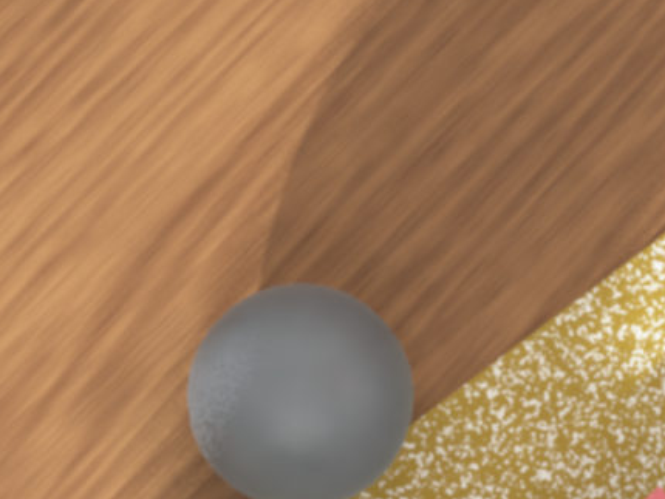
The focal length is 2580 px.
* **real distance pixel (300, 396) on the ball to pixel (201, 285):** 7.9 cm
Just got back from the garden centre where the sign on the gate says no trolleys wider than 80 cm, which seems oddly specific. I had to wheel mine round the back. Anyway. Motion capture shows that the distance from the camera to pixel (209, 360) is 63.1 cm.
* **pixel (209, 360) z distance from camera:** 63.1 cm
